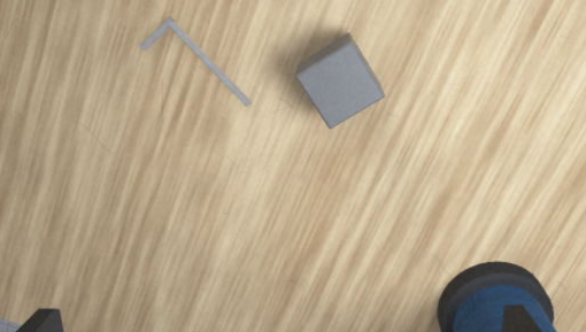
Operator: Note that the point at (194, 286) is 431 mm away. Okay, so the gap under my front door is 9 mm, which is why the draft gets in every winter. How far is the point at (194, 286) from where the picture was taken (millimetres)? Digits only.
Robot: 431
